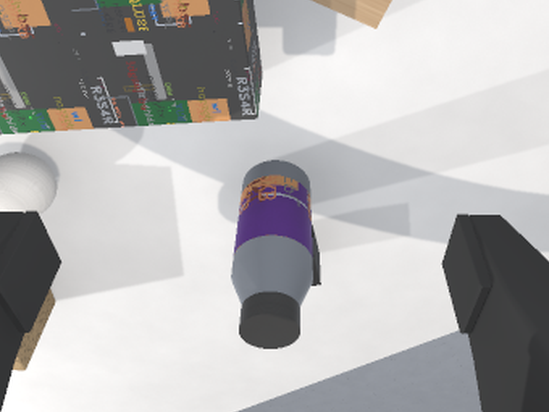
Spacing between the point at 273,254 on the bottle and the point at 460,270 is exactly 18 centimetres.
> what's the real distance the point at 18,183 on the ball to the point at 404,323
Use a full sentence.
Measured point to point, the point at 18,183 on the ball and the point at 404,323 are 35 centimetres apart.
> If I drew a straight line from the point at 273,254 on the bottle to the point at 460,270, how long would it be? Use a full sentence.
Measured point to point, the point at 273,254 on the bottle and the point at 460,270 are 18 centimetres apart.
